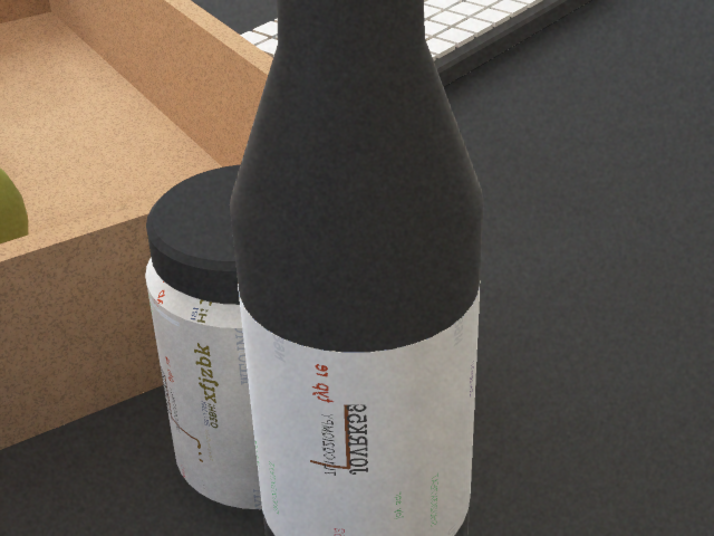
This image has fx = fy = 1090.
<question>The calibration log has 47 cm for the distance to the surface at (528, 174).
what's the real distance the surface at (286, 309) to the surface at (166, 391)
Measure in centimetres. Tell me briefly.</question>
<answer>I get 10.2 cm.</answer>
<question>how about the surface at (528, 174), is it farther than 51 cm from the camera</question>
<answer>no</answer>
